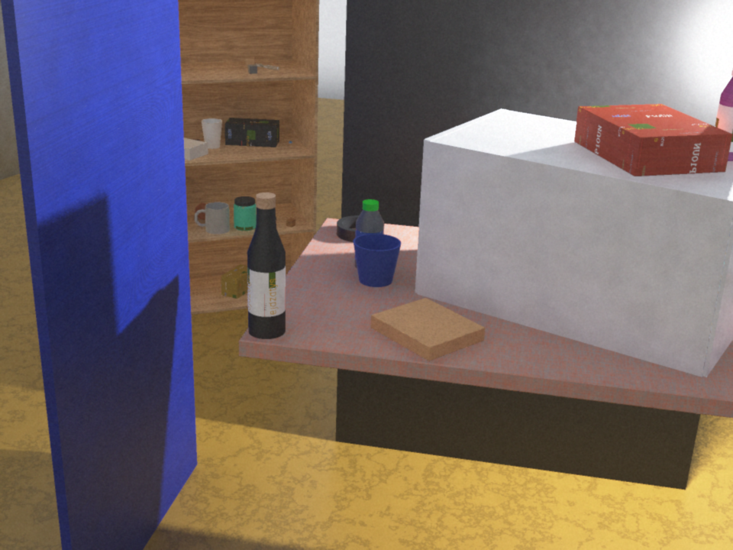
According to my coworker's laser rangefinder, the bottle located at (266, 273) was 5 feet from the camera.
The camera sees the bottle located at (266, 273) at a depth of 5 feet.
